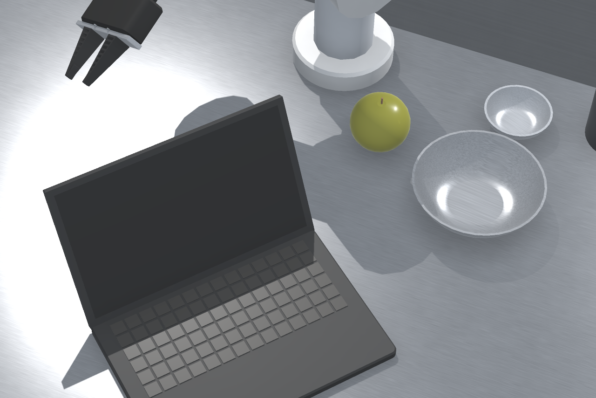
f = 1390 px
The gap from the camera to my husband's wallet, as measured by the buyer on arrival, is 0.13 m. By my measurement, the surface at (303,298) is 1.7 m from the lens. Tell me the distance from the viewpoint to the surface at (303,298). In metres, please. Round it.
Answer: 1.7 m
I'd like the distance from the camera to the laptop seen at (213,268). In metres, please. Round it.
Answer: approximately 1.7 m
